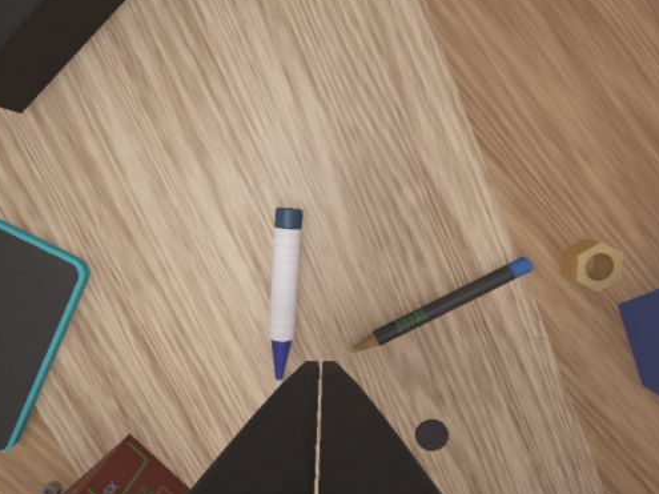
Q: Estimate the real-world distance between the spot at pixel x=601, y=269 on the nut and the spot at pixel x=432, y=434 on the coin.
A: 14.7 cm
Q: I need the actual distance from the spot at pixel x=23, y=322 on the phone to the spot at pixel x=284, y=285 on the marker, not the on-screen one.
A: 16.2 cm
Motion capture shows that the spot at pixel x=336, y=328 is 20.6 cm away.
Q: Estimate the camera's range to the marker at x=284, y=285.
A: 18.5 cm
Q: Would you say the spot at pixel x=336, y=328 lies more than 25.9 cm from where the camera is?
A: No
